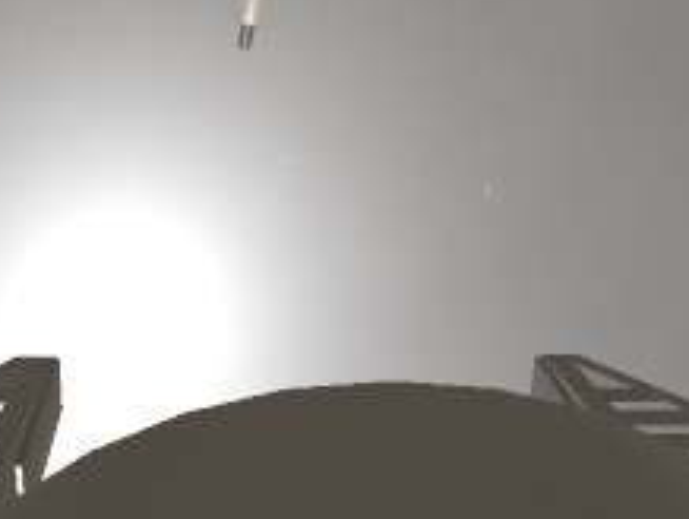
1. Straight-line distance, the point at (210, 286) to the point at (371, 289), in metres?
0.07 m
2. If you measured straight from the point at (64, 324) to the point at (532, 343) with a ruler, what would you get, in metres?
0.22 m
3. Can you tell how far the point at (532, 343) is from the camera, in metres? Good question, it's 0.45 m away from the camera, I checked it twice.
0.45 m
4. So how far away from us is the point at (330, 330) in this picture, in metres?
0.44 m
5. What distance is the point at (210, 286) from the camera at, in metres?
0.42 m
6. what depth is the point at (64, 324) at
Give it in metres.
0.42 m
